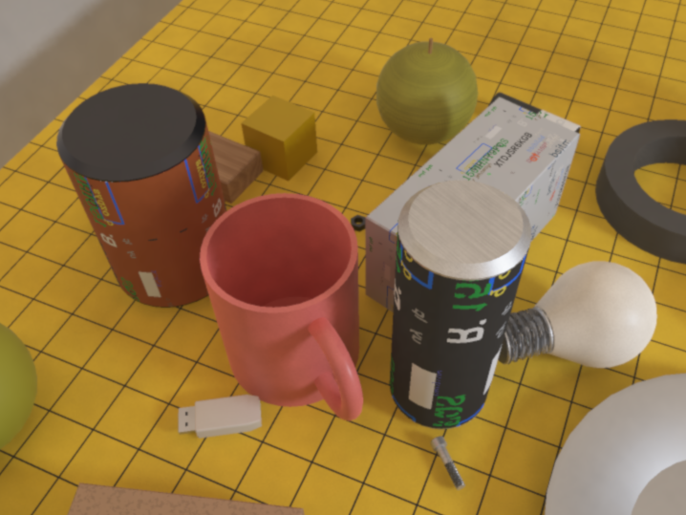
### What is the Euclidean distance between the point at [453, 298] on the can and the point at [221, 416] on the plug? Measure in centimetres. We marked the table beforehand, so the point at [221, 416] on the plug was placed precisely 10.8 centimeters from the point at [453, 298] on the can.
10.8 centimeters.

